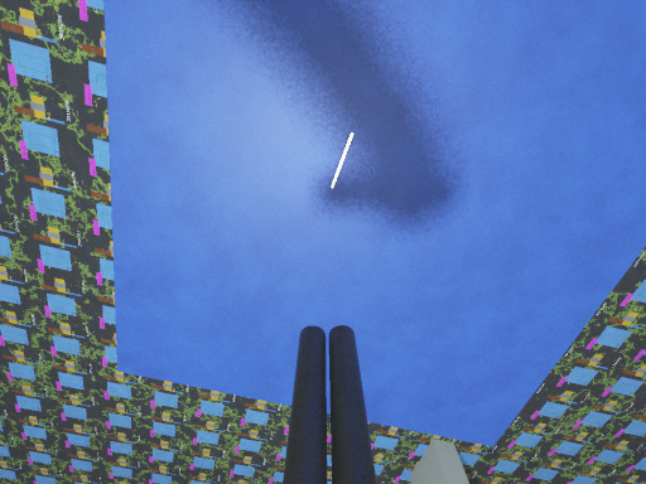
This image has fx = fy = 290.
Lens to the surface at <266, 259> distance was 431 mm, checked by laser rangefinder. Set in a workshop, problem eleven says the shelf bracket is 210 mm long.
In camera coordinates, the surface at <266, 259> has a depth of 431 mm.
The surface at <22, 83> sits 1225 mm from the camera.
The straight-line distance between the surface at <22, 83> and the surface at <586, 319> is 2043 mm.
